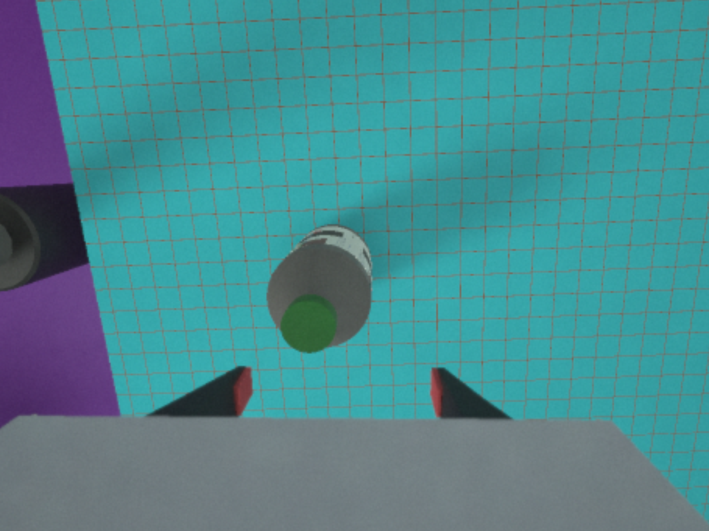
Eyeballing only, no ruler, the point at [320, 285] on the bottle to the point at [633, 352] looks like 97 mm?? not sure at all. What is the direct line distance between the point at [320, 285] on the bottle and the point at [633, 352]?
About 332 mm

